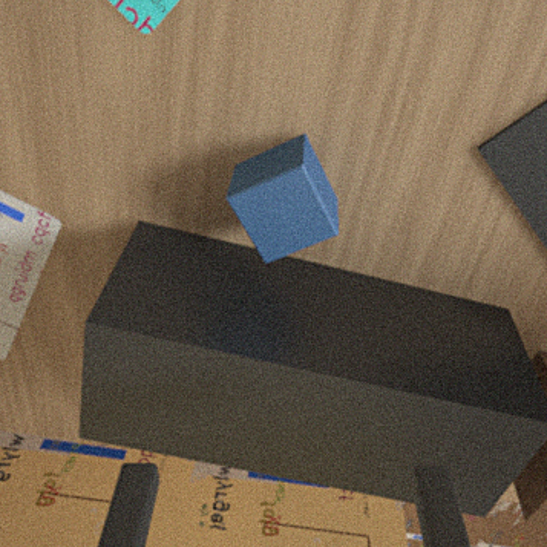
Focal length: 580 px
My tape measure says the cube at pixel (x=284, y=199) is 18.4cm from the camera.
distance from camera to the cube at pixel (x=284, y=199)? The z-distance from the camera to the cube at pixel (x=284, y=199) is 18.4cm.
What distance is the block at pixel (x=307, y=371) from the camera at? The block at pixel (x=307, y=371) is at a depth of 17.8cm.
